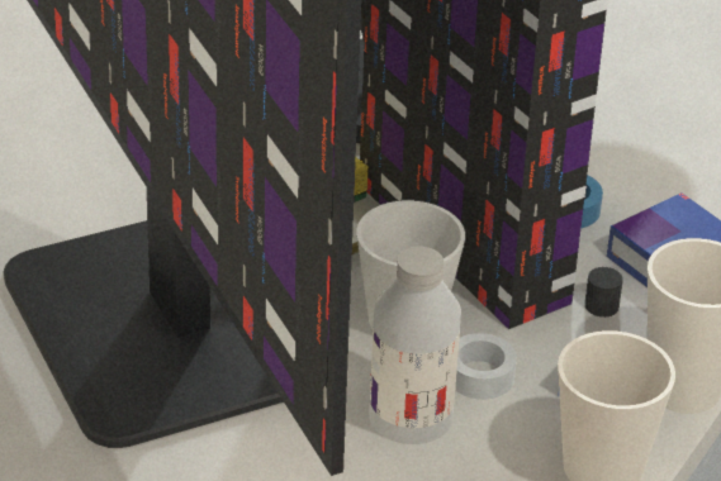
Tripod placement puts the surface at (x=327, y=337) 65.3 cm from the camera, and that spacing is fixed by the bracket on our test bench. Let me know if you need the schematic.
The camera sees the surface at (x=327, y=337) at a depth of 65.3 cm.
